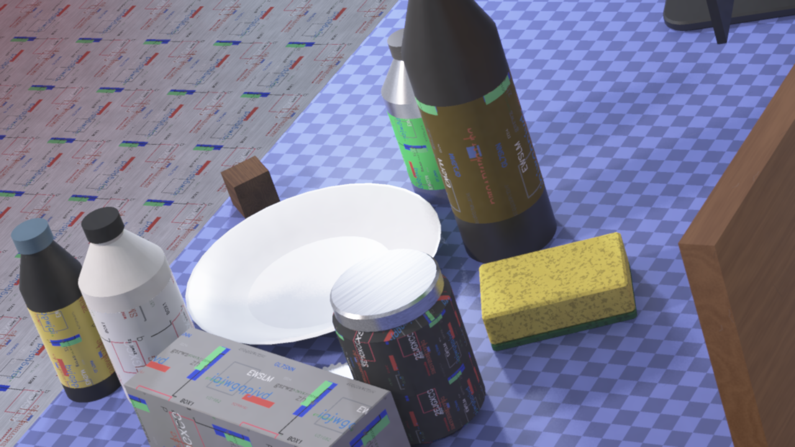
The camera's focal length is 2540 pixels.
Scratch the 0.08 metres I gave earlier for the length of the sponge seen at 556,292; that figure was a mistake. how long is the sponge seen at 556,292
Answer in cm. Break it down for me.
Distance from the camera ≈ 189.0 cm
Opposite edges: (481, 309), (630, 274)
Apparent span = √((630 - 481)² + (309 - 274)²) = 153 px
Real span = distance from the camera · apparent span / focal length = 189.0 · 153 / 2540 = 11.4 cm
